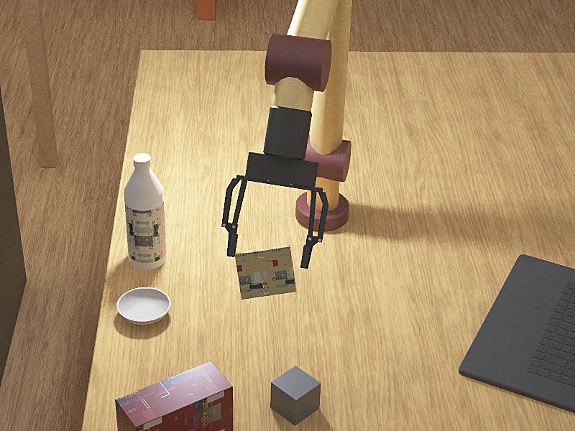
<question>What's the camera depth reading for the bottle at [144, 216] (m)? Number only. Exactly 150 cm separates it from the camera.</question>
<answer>1.5</answer>
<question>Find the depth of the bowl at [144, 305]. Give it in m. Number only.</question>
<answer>1.48</answer>
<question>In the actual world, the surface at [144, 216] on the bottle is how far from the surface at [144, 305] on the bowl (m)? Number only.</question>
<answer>0.12</answer>
